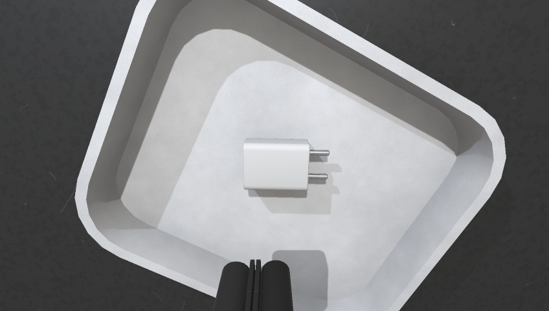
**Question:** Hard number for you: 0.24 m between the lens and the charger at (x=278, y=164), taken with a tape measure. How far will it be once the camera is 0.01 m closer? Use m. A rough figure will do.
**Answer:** 0.23 m

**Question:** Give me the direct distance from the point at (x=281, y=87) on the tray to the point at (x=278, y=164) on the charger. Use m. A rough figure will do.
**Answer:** about 0.07 m

